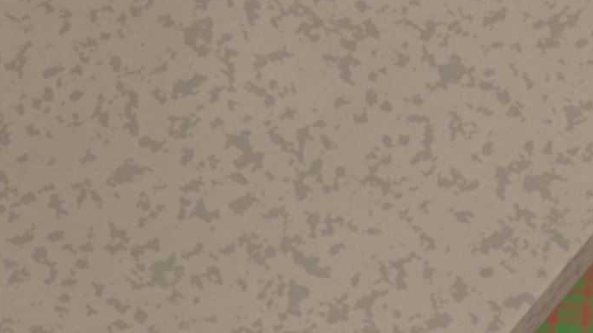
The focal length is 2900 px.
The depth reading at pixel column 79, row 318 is 403 mm.
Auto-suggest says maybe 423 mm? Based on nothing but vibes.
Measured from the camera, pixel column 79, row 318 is 403 mm away.
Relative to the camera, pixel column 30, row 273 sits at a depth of 405 mm.
